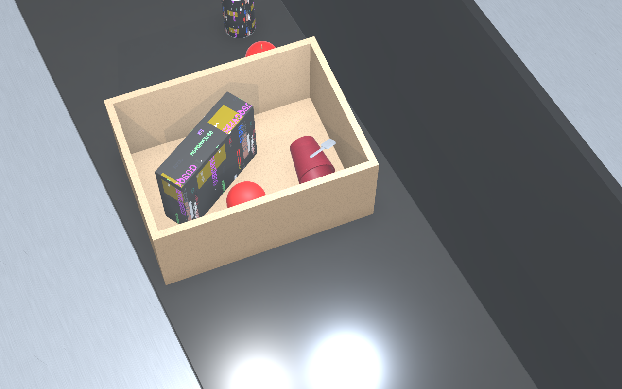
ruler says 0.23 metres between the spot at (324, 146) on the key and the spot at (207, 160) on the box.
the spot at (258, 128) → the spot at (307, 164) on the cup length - 0.17 metres
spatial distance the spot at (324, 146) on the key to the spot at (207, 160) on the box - 0.23 metres
